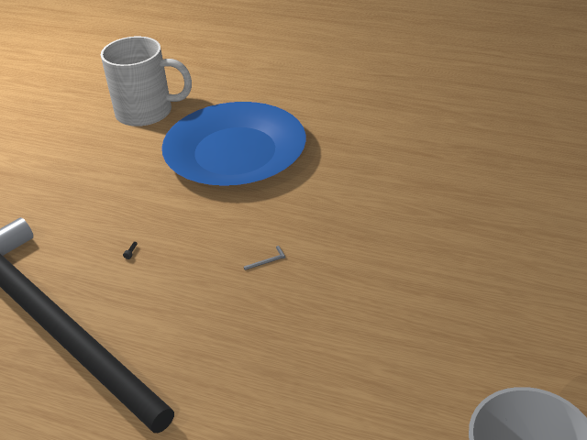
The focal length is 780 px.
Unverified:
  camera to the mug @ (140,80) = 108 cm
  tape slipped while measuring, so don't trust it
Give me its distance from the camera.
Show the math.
Real span ≈ 10.5 cm
Opposite edges: (108, 88), (186, 69)
Apparent span = √((186 - 108)² + (88 - 69)²) = 80 px
Distance from the camera = focal length × real span / apparent span = 780 × 10.5 / 80 = 102.4 cm
